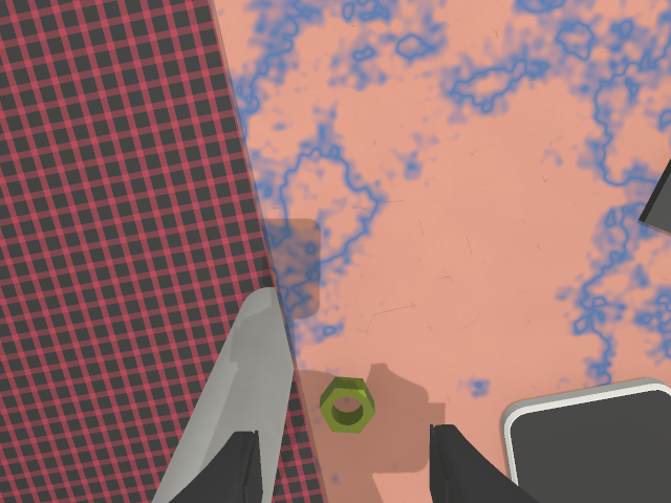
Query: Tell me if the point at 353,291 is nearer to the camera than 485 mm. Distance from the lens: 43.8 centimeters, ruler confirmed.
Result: yep
